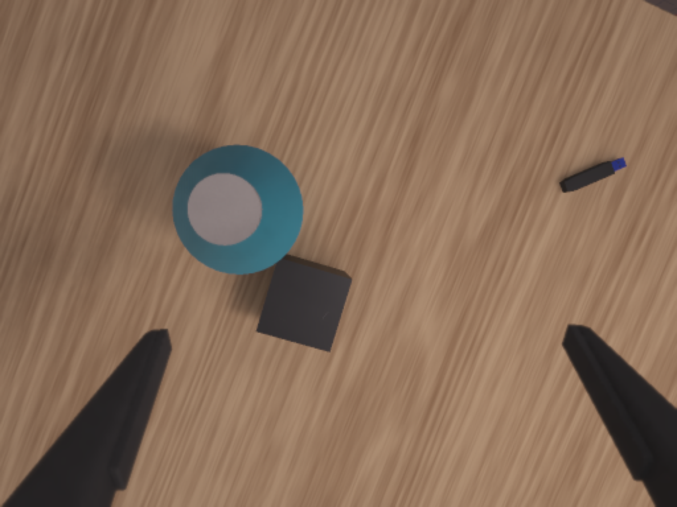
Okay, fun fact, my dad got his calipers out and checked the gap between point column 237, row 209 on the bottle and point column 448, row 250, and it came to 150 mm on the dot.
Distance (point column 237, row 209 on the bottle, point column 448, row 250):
150 mm.
